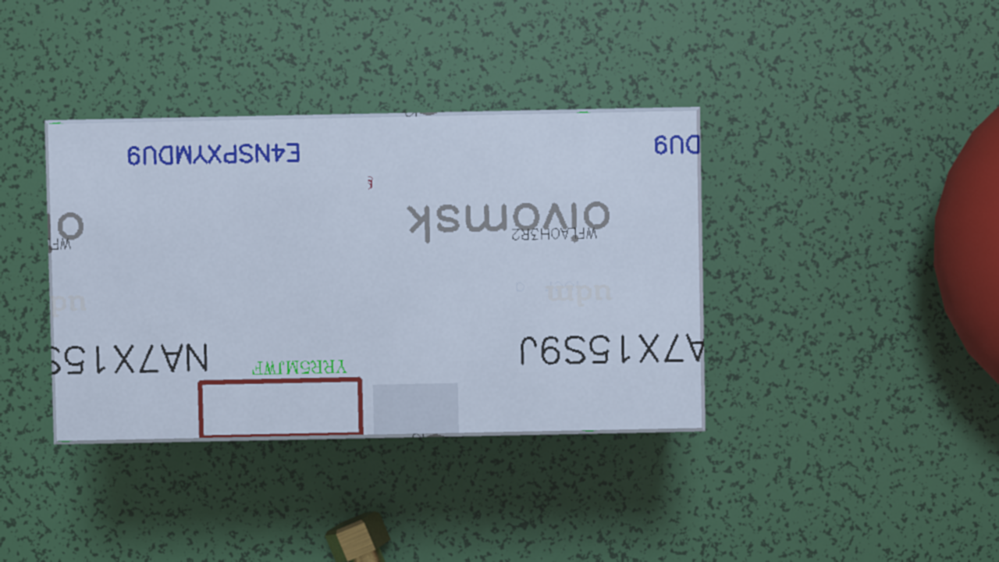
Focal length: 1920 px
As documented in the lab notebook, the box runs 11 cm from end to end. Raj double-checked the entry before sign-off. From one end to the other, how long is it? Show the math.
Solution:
Physical size ≈ 11.0 cm, as given
No estimate is needed, so the answer is 11.0 cm.
